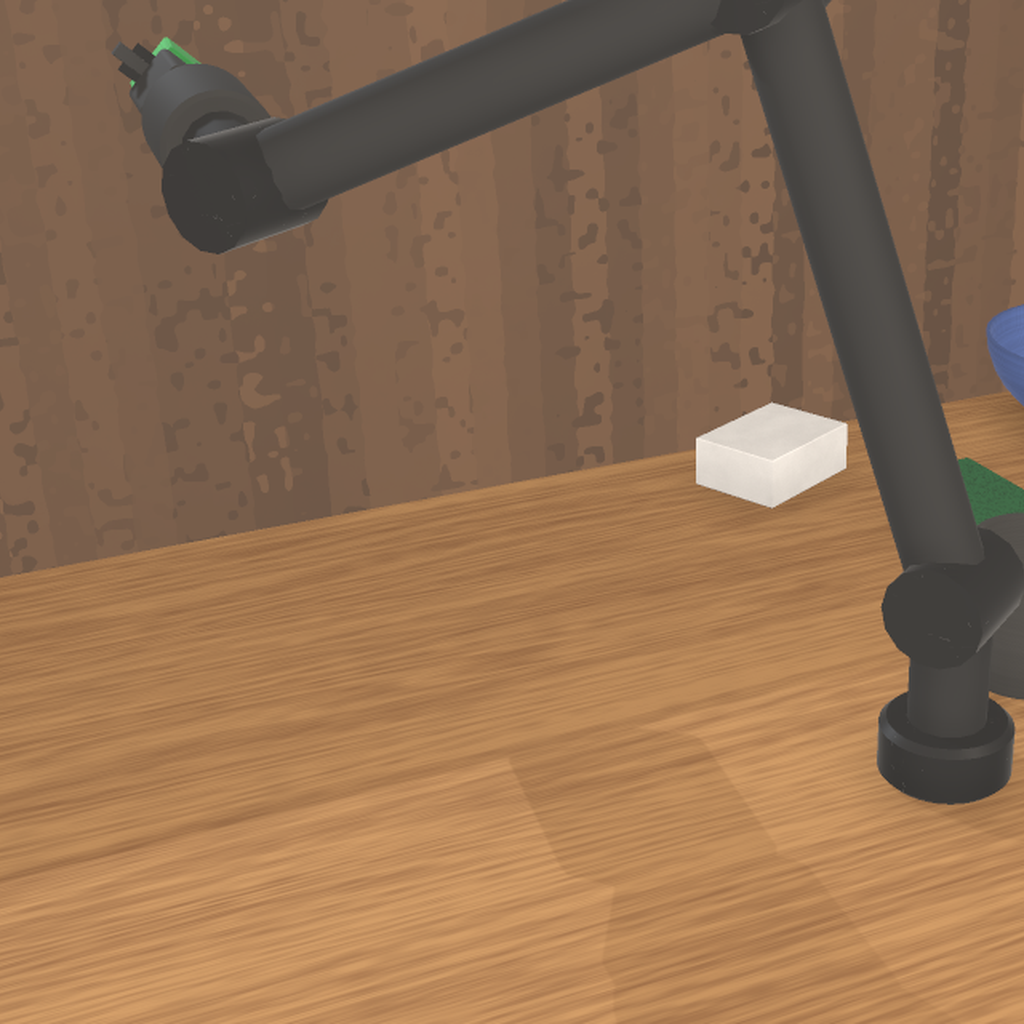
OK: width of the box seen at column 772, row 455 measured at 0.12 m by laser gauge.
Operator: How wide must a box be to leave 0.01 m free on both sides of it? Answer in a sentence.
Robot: That comes to 0.14 m.
